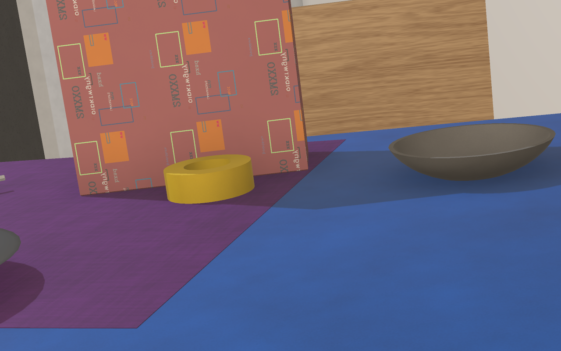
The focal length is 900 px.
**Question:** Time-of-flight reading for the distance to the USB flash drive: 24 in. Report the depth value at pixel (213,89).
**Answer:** 24.5 in.

